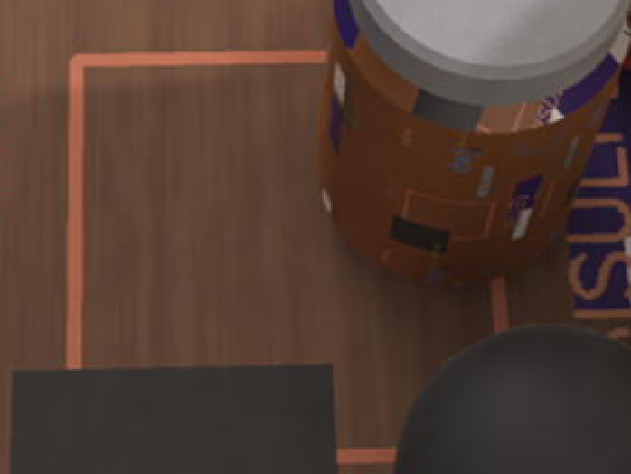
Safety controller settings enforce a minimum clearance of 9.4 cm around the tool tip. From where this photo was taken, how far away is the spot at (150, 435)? ~49.7 cm
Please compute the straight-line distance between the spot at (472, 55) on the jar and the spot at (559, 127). ~3.2 cm
